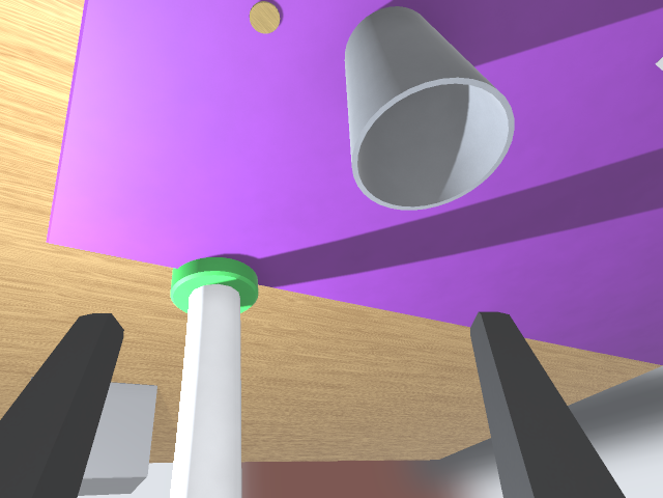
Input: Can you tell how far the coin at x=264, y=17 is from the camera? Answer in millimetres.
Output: 260 mm.
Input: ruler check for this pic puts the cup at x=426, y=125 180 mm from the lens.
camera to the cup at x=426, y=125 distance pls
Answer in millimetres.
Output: 180 mm.
